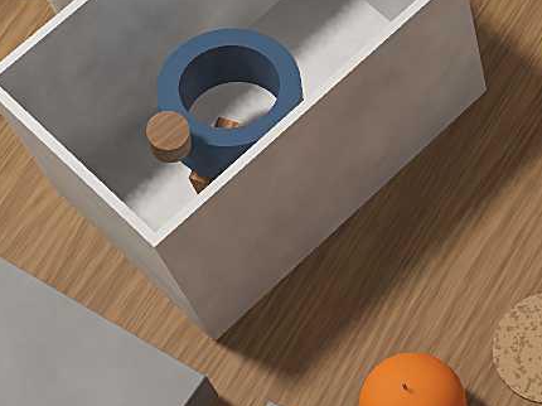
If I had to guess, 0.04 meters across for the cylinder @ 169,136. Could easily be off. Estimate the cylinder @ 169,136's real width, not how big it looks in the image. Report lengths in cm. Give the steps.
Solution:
Distance ≈ 126.8 cm
Opposite edges: (147, 139), (190, 134)
Size in the image = √((190 − 147)² + (139 − 134)²) = 43 px
Focal length ≈ 1750 px
Real size = distance × size in the image ÷ focal length = 126.8 × 43 ÷ 1750 = 3.1 cm
